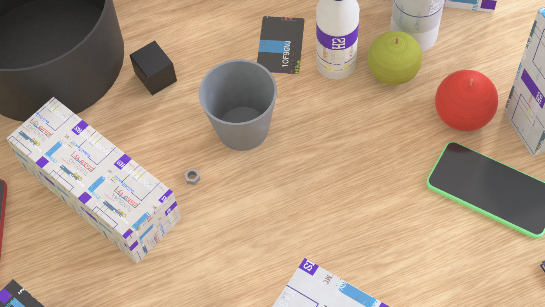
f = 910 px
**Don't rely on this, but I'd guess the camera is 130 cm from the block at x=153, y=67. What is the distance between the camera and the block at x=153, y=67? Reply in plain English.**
Measured from the camera, the block at x=153, y=67 is 109.1 cm away.

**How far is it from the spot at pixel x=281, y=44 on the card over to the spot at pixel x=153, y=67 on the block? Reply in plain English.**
Taking depth into account, the spot at pixel x=281, y=44 on the card and the spot at pixel x=153, y=67 on the block are 16.8 cm apart.

